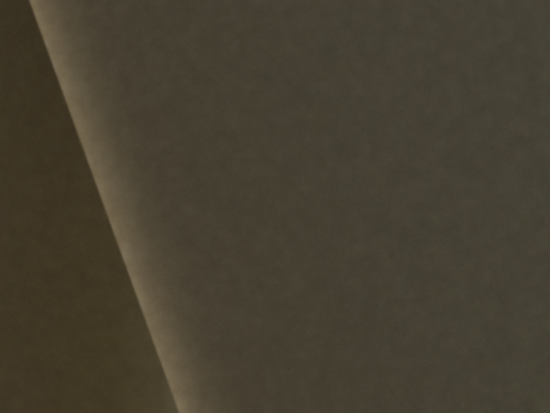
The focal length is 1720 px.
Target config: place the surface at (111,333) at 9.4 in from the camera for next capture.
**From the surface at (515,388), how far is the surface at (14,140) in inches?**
5.3 in.

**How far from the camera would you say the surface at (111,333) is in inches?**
10.8 in.

